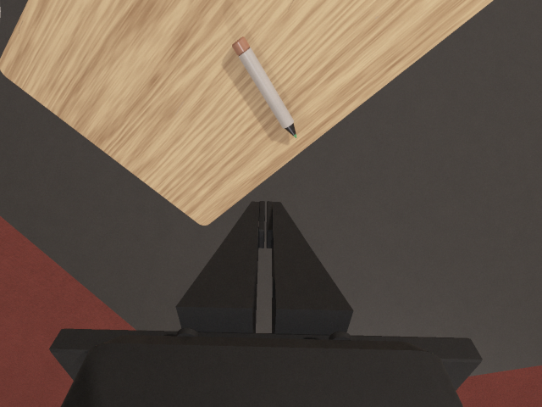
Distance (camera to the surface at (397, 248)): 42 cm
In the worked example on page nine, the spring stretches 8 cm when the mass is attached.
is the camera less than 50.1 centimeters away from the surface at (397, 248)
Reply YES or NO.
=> YES
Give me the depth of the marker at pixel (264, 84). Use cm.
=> 28 centimeters.
